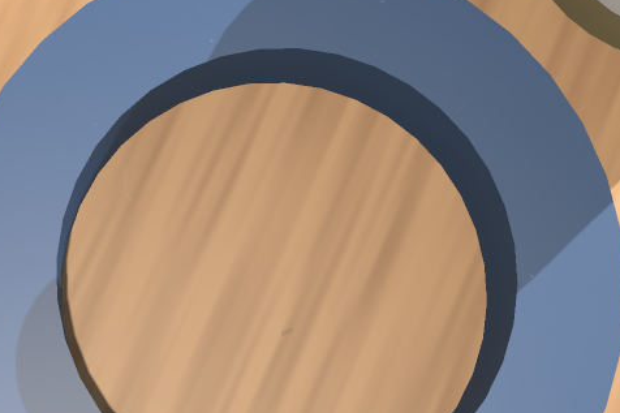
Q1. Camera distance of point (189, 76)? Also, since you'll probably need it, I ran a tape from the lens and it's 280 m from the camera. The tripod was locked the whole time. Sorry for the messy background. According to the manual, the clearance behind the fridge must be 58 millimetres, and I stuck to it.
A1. It looks closer to 283 millimetres, so I'd double-check that 280 m.

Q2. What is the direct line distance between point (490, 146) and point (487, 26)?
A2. Roughly 21 millimetres in a straight line.

